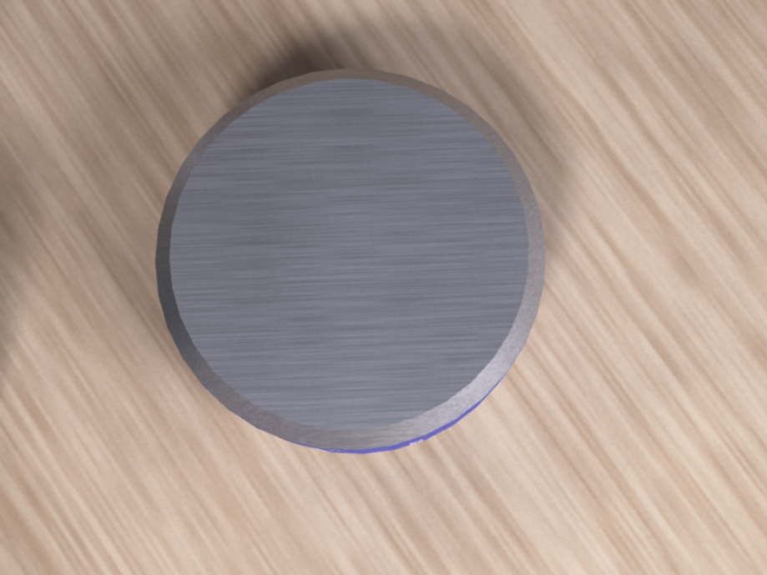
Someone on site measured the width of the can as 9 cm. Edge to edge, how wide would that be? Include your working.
Physical span = 9.0 cm (your figure)
No estimate is needed, so the answer is 9.0 cm.
